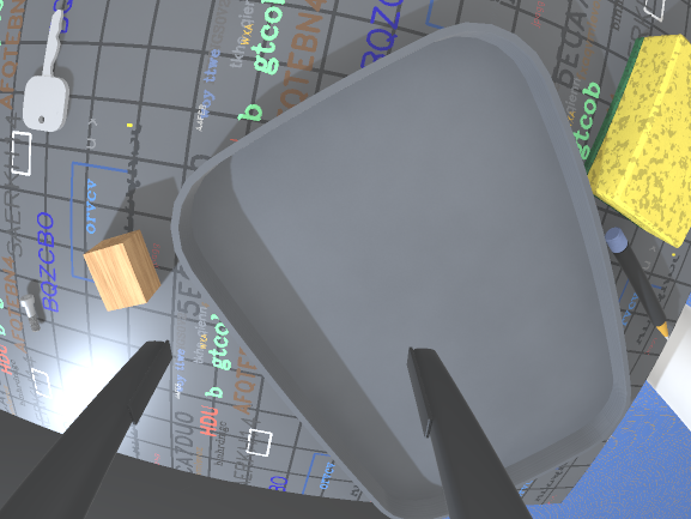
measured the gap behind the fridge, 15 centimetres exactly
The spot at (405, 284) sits 20 centimetres from the camera.
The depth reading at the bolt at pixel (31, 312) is 20 centimetres.
